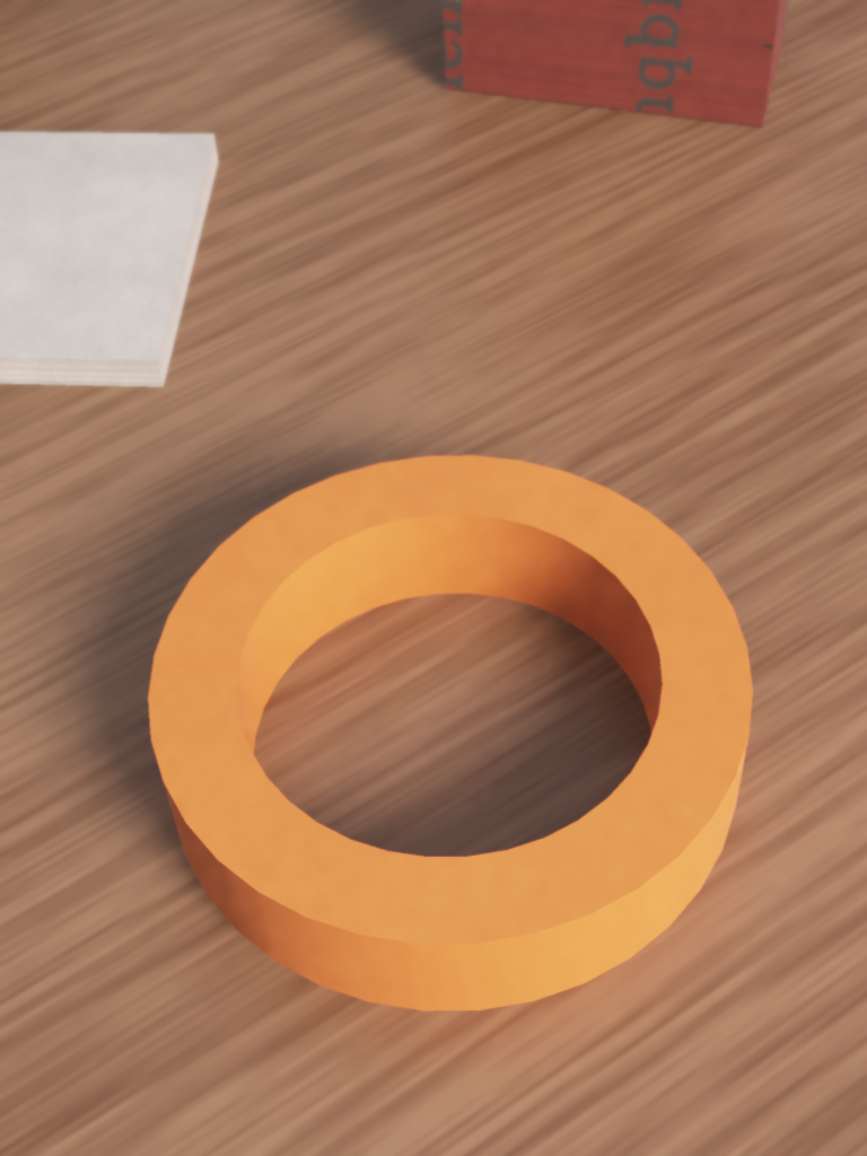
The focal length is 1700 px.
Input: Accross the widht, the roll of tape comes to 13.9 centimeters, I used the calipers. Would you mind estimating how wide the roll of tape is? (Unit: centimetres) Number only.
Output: 13.9
